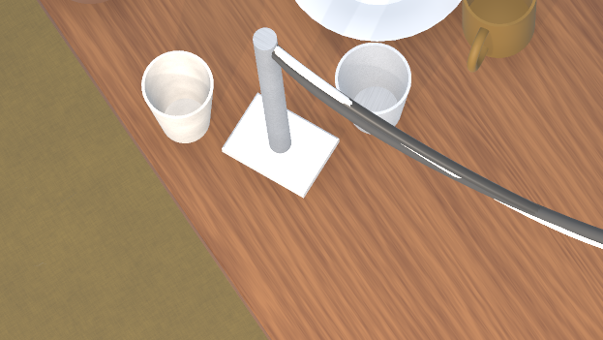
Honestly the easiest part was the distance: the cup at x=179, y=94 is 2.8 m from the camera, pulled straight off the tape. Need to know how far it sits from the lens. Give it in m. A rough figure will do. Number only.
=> 2.8
